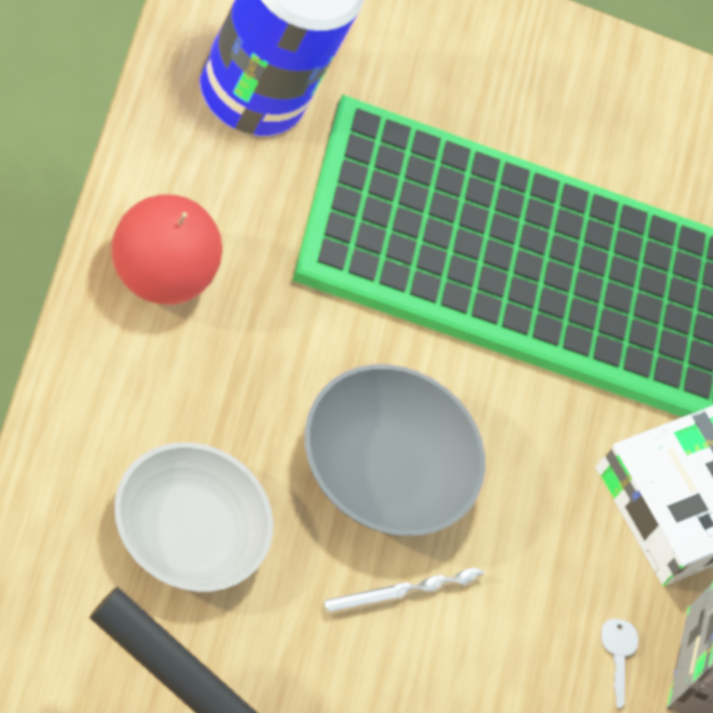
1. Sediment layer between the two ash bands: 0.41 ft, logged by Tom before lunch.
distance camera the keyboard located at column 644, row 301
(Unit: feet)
approximately 6 ft
